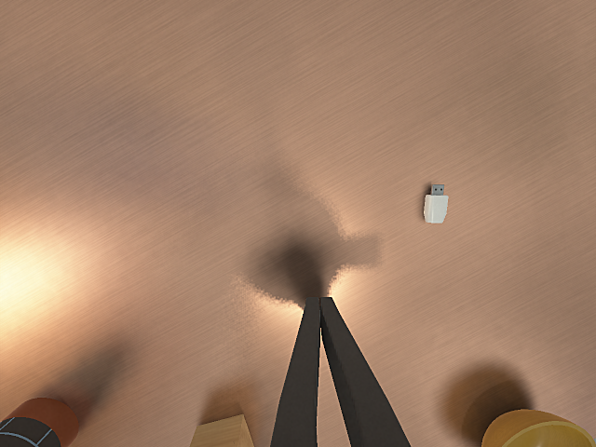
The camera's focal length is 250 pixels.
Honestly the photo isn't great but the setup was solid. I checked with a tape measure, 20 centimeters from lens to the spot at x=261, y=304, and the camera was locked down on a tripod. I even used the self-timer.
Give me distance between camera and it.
20 centimeters

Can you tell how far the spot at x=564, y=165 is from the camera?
Roughly 19.5 centimeters

